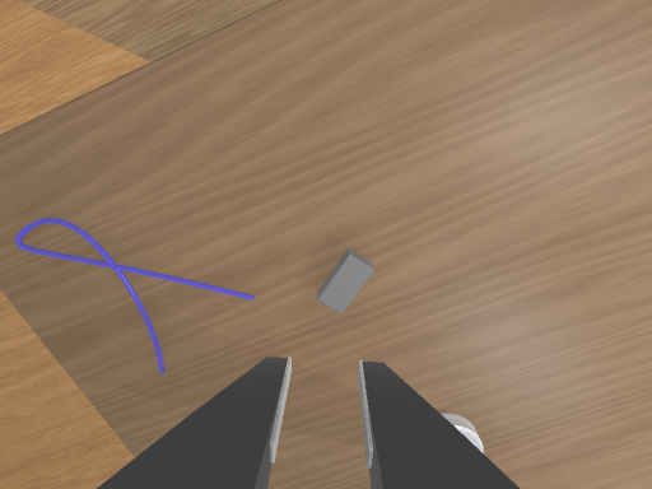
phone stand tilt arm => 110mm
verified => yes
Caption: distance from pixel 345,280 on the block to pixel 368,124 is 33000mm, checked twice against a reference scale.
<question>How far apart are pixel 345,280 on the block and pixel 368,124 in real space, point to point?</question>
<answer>Roughly 144mm. The 33000mm figure must have the wrong number or unit.</answer>
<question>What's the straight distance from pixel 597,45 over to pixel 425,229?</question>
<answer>205mm</answer>
